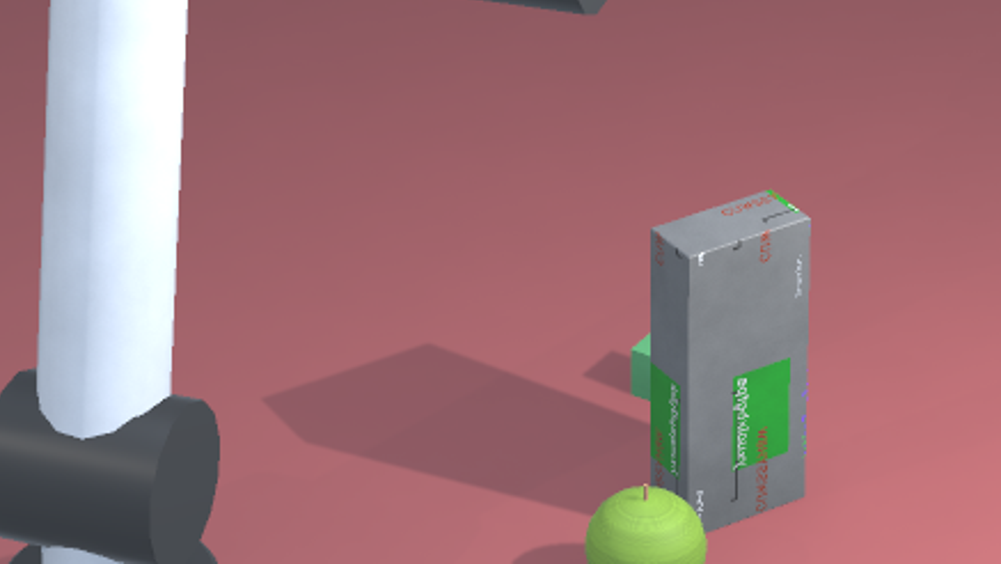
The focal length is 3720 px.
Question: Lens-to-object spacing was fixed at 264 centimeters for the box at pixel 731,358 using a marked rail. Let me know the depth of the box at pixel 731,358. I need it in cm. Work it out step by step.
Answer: Depth ~ 264.0 cm, as given
So the depth is 264.0 cm.
